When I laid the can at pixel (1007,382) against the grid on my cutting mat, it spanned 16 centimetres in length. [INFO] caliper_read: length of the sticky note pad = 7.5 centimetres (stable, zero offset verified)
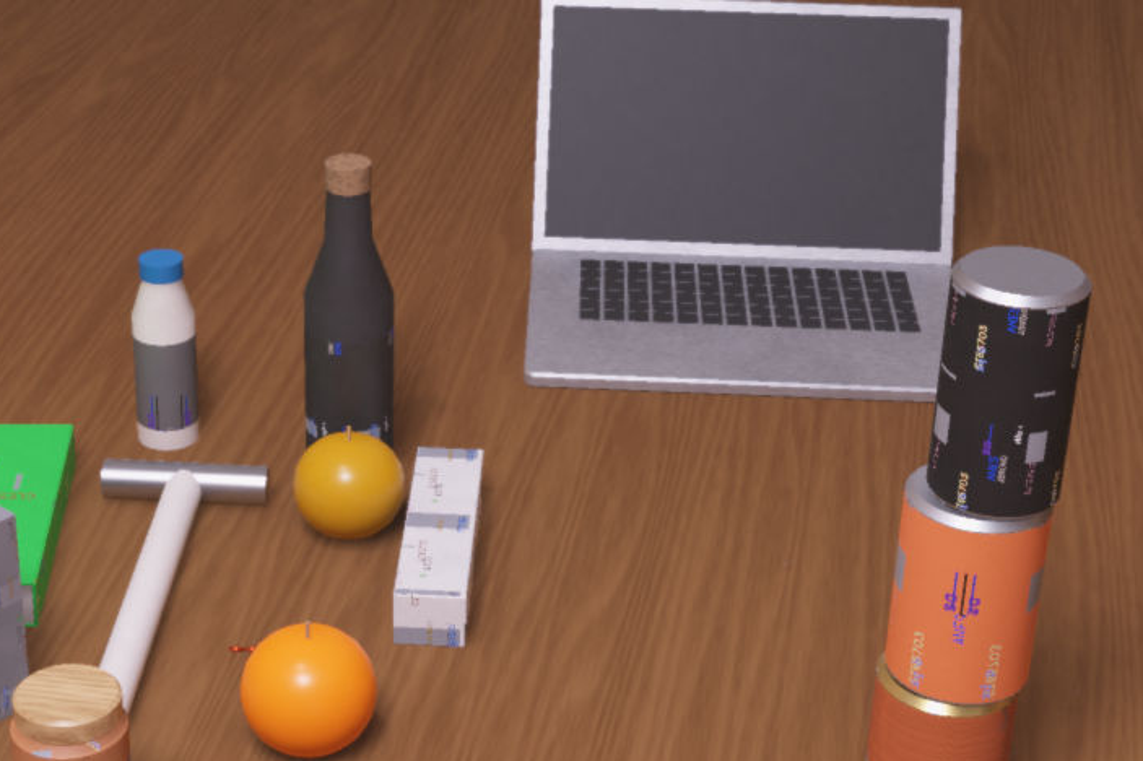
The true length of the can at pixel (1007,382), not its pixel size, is 16 centimetres.
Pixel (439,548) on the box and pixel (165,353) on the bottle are 33 centimetres apart.
